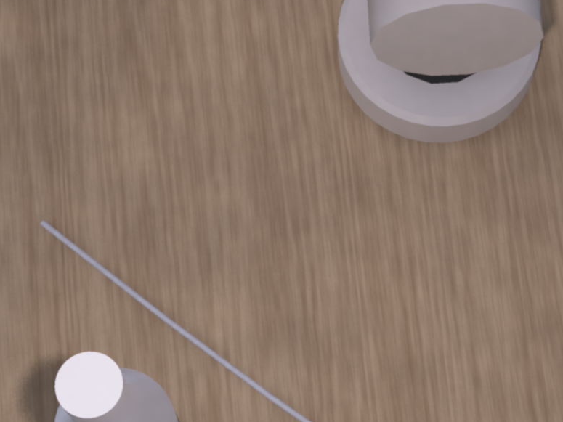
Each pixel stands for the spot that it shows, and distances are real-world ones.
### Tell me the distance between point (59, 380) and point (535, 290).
35.1 cm

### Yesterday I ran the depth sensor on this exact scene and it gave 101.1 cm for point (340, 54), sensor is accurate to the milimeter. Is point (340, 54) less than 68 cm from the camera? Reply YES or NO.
NO

